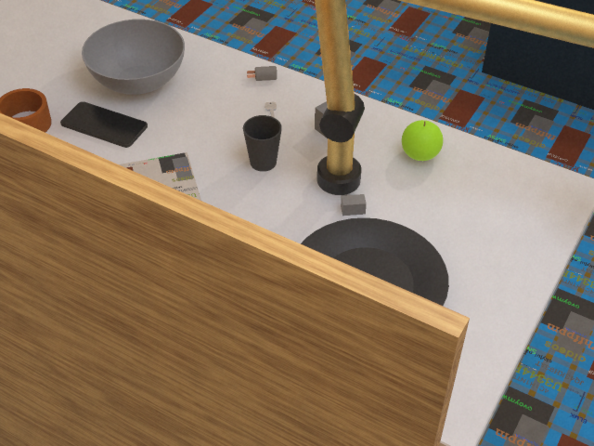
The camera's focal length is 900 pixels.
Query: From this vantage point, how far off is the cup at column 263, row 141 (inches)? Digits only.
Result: 60
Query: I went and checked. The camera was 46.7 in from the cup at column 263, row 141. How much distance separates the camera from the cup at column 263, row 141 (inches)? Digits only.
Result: 46.7
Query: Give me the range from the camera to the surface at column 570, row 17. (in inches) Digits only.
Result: 38.7
